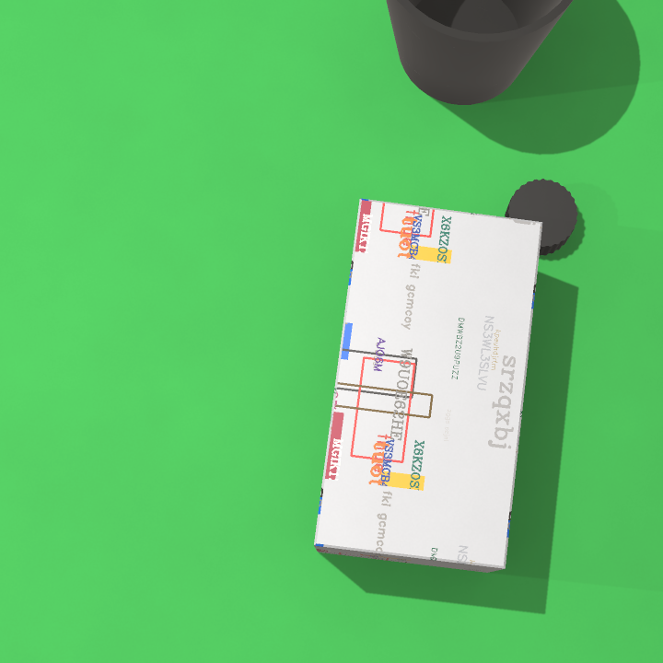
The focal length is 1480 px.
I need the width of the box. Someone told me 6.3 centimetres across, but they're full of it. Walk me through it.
Depth ≈ 52.2 cm
Edge pixels: (336, 374), (523, 398)
Size in the image = √((523 − 336)² + (398 − 374)²) = 189 px
True size = depth × size in the image ÷ focal length = 52.2 × 189 ÷ 1480 = 6.7 cm
